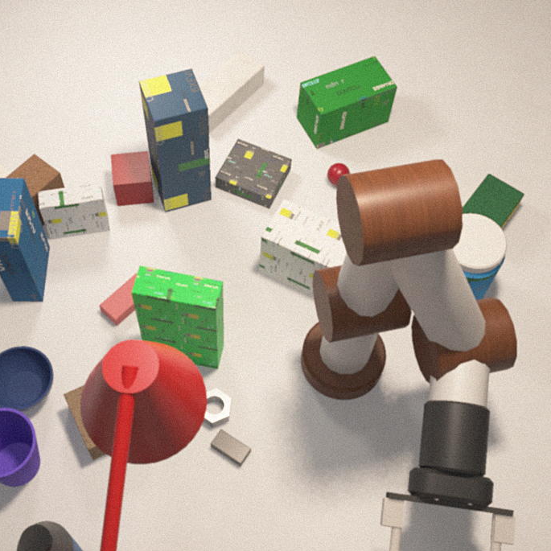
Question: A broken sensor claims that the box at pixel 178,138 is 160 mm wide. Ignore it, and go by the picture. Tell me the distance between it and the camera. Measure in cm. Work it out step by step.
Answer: Real span ~ 7.7 cm
Edges: (148, 144), (209, 136)
Apparent span = sqrt((209 - 148)**2 + (144 - 136)**2) = 62 px
Focal length ~ 820 px
Distance from the camera = focal length * real span / apparent span = 820 * 7.7 / 62 = 101.8 cm
